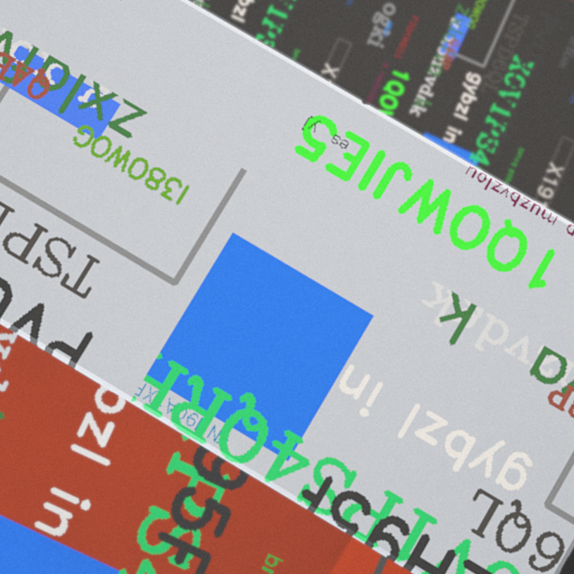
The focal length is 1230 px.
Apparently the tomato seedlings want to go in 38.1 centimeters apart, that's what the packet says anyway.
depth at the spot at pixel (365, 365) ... 17.9 centimeters.
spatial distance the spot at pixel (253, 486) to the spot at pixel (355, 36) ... 80.1 centimeters.
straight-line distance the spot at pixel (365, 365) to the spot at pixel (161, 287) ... 3.2 centimeters.
